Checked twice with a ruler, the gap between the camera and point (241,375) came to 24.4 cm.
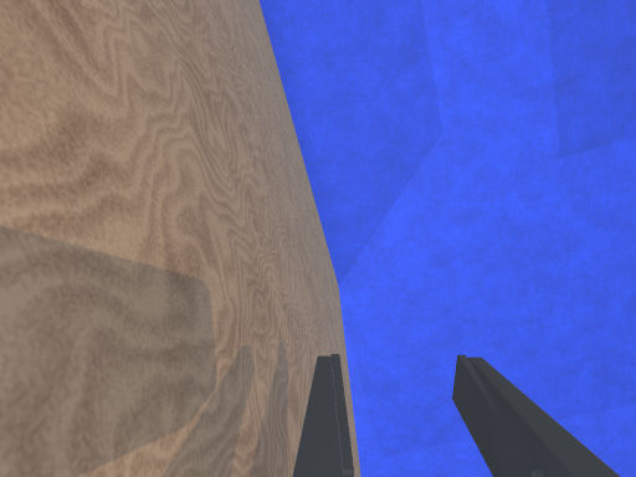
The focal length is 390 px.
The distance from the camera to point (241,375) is 24.4 cm.
